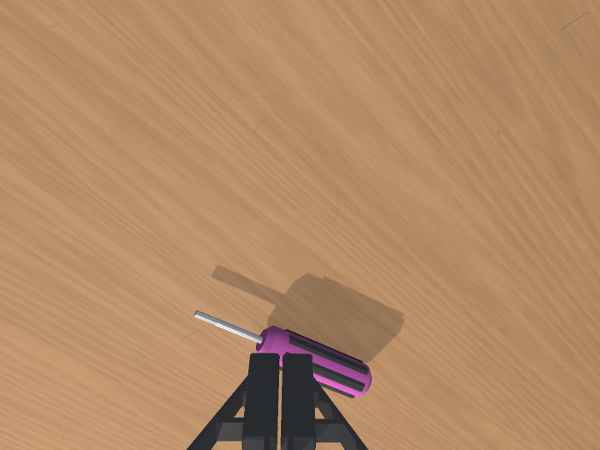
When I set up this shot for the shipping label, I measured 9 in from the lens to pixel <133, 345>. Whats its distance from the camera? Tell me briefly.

9 in.

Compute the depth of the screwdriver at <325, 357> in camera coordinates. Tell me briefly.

8.7 in from the camera.

